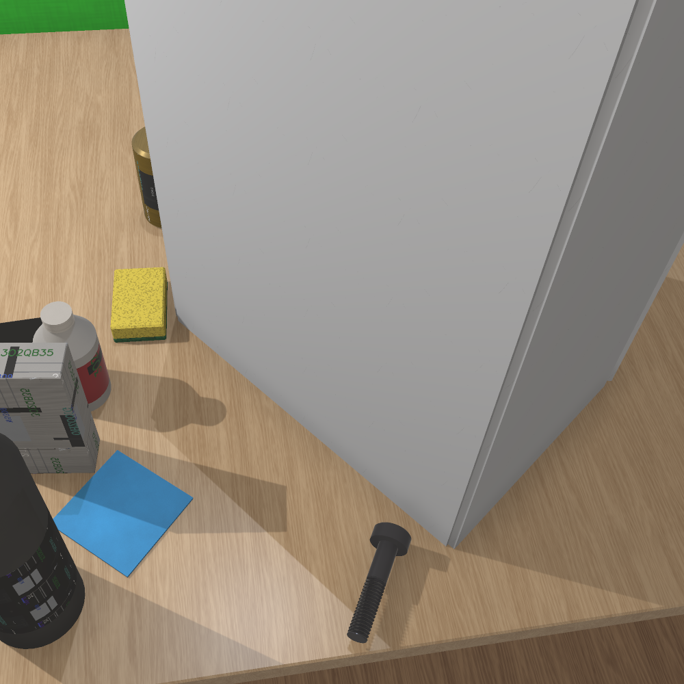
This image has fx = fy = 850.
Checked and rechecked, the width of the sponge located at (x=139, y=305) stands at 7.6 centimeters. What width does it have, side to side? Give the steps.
Physical span ~ 7.6 cm (your figure)
So the width is 7.6 cm.
